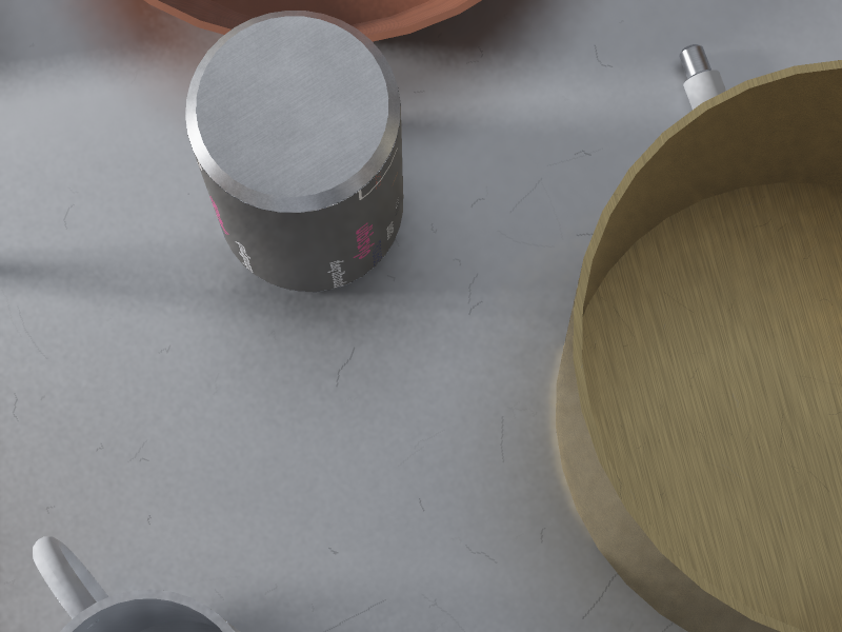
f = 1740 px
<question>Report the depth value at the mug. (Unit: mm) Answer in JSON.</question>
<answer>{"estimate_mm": 582}</answer>
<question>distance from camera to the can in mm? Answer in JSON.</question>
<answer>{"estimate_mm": 592}</answer>
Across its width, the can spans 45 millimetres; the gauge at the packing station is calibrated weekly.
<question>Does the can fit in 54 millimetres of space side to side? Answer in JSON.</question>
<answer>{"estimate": true}</answer>
